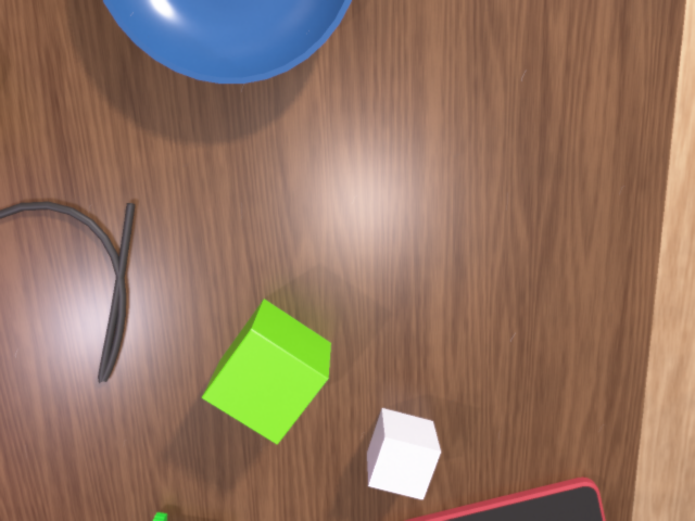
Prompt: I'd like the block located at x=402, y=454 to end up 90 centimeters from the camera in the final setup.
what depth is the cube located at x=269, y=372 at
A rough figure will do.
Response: 32 centimeters

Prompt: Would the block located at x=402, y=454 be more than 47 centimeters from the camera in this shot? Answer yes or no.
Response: No

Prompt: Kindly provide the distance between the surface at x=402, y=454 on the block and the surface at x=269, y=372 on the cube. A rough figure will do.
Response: 10 centimeters

